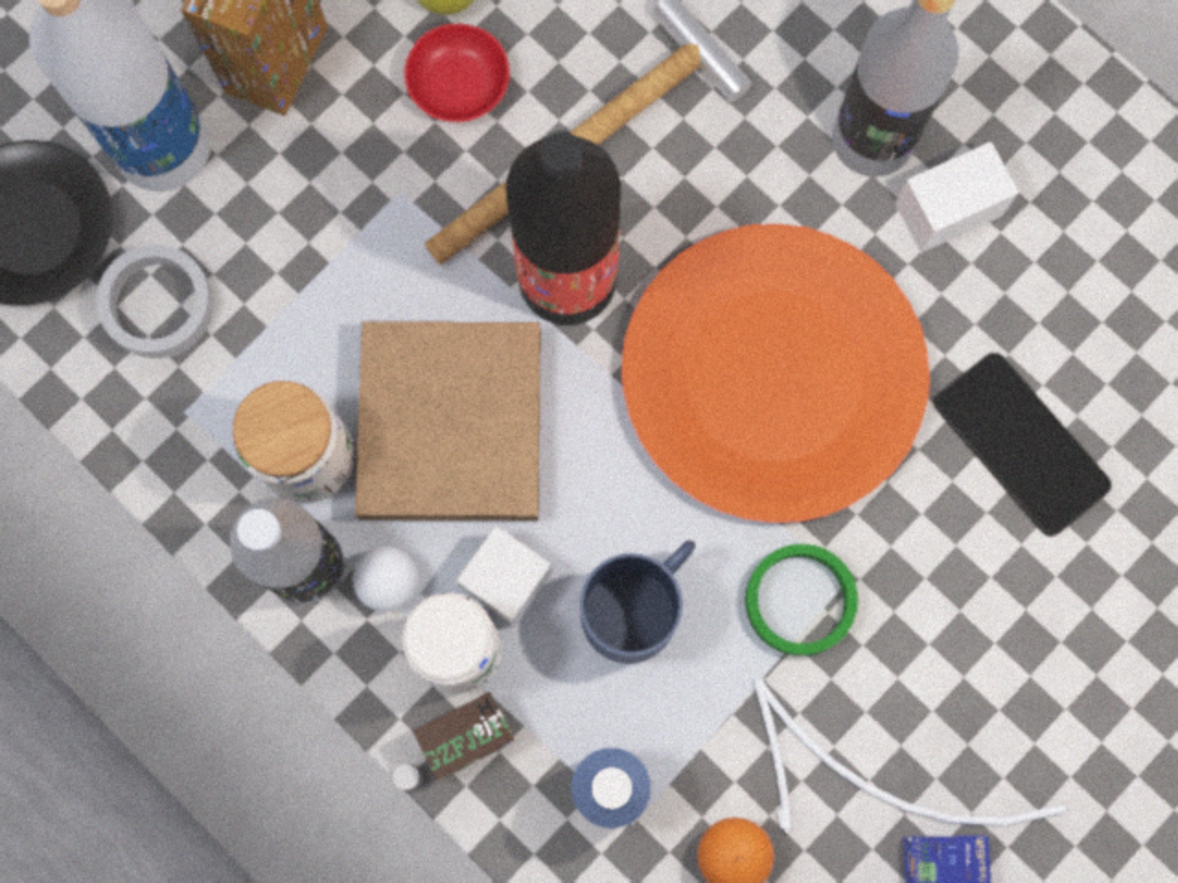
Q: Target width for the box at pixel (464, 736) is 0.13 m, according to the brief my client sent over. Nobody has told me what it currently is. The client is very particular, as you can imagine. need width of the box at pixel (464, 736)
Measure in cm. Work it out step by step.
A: Depth ~ 136.6 cm
Edges: (451, 711), (476, 760)
Apparent span = sqrt((476 - 451)**2 + (760 - 711)**2) = 55 px
Focal length ~ 1670 px
True span = depth * apparent span / focal length = 136.6 * 55 / 1670 = 4.5 cm
